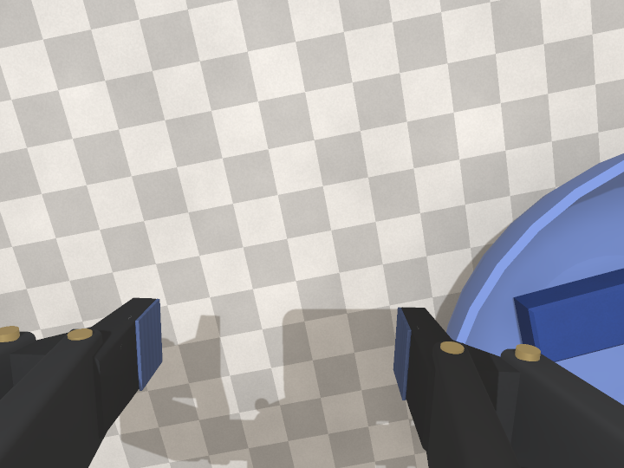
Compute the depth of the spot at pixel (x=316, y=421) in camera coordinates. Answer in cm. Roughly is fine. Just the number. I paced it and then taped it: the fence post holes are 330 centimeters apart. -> 21
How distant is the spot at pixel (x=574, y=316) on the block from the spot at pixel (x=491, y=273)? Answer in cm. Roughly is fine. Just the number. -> 7
